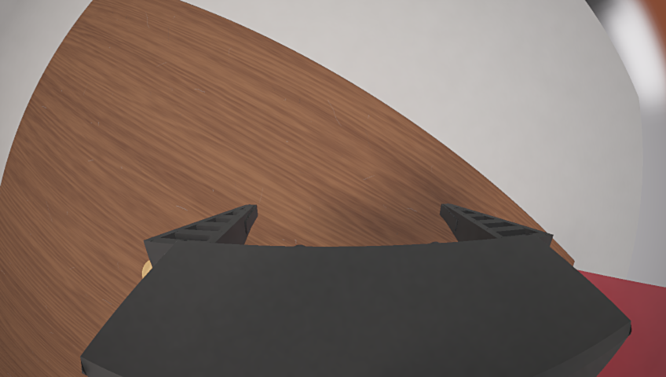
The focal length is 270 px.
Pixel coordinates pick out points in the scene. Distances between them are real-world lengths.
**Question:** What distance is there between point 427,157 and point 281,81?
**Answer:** ~151 mm

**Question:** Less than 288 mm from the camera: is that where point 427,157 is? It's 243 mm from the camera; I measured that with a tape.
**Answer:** yes

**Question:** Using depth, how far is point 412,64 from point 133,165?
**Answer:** ~1273 mm

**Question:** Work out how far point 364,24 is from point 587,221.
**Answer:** ~2364 mm

